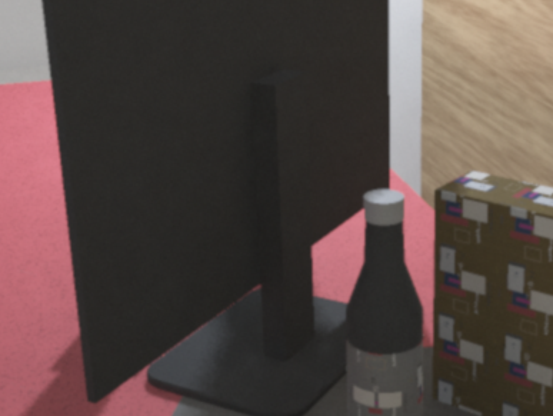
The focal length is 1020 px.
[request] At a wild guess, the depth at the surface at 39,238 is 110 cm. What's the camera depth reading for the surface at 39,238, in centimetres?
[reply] 132.3
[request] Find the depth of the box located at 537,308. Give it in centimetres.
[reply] 82
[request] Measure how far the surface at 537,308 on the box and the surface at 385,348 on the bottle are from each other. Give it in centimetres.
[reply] 14.1
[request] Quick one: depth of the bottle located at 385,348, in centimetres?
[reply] 77.1
